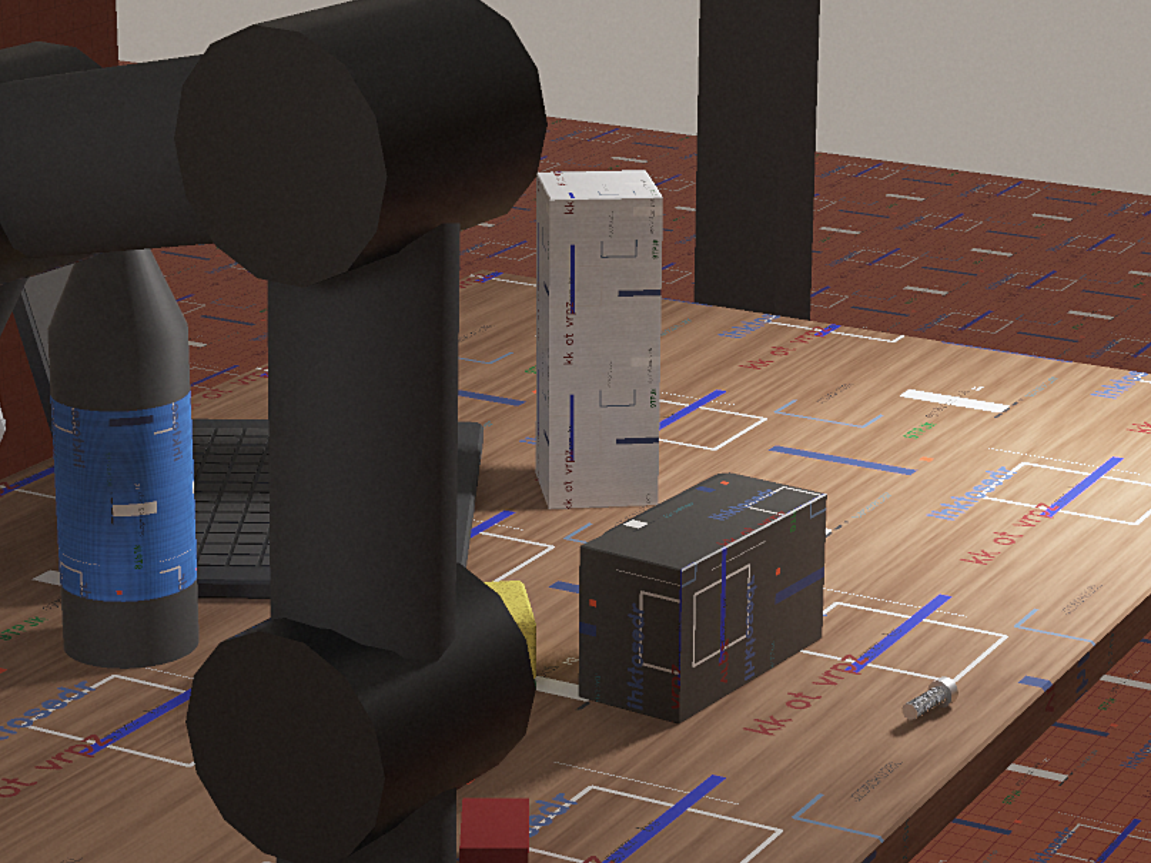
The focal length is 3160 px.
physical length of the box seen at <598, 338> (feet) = 0.7
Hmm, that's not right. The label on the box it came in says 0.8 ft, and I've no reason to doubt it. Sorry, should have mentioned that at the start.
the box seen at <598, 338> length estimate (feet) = 0.8
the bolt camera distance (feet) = 6.4
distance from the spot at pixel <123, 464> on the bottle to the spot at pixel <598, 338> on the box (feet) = 1.4
